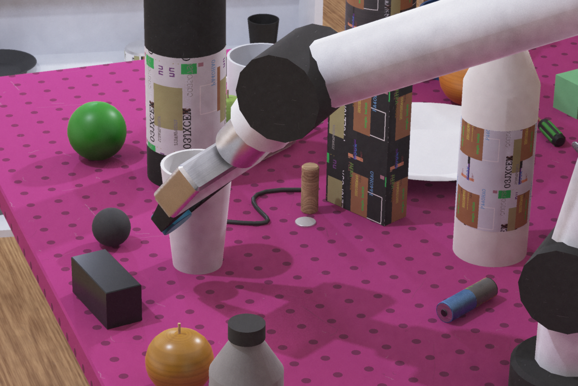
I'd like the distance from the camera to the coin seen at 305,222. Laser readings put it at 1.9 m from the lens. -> 1.9 m
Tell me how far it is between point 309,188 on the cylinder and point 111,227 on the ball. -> 0.2 m
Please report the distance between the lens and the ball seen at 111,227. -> 1.8 m
